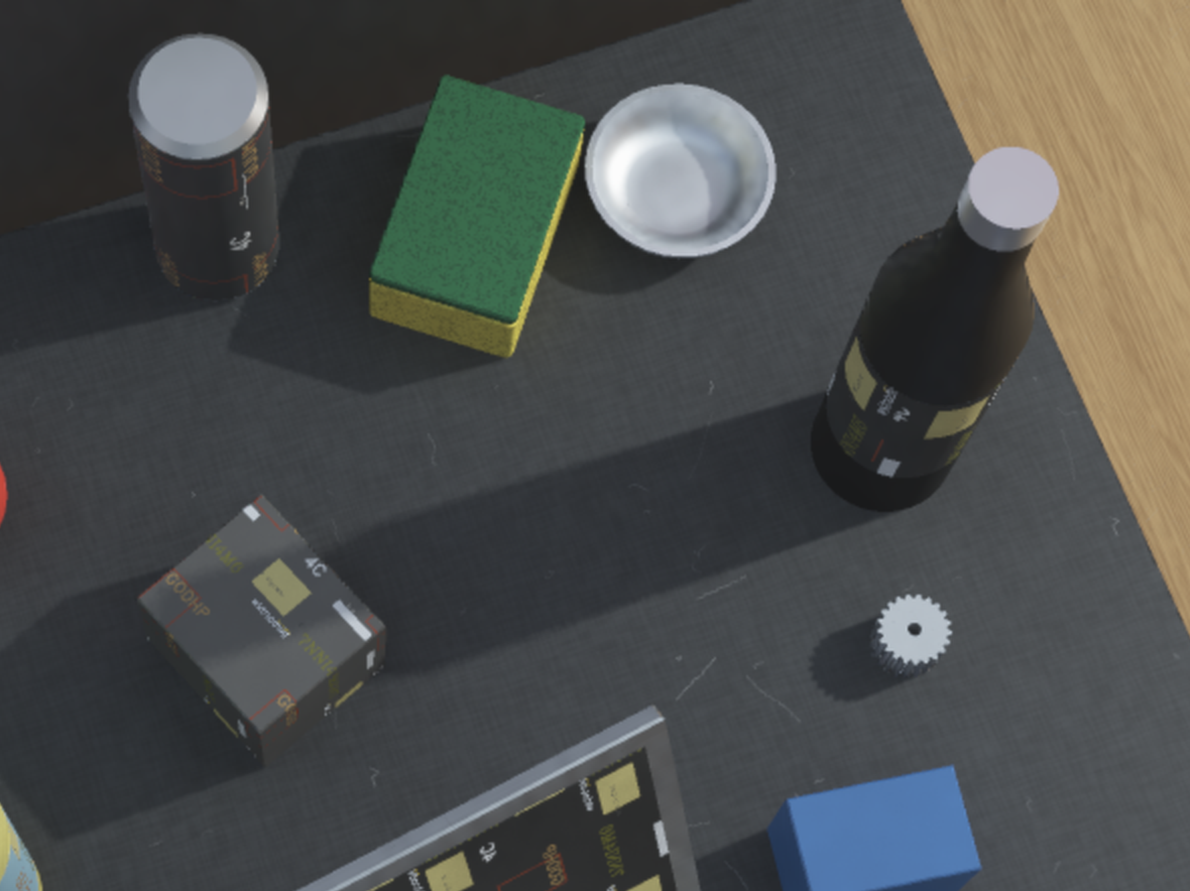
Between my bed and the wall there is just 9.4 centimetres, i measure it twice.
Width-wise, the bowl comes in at 8 centimetres.
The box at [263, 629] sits 101 centimetres from the camera.
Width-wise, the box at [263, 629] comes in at 8 centimetres.
